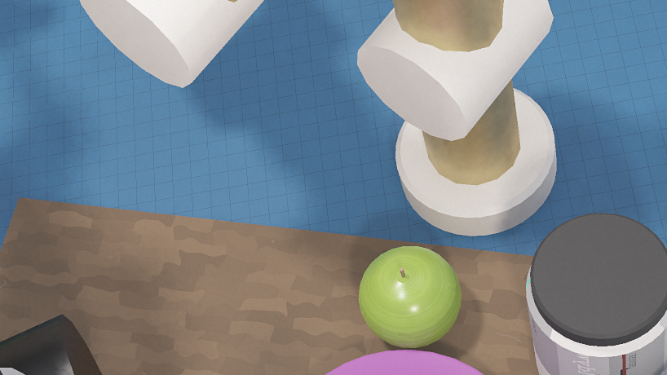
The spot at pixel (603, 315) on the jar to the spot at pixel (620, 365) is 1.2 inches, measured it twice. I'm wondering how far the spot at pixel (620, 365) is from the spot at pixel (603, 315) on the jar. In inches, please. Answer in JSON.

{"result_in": 1.2}

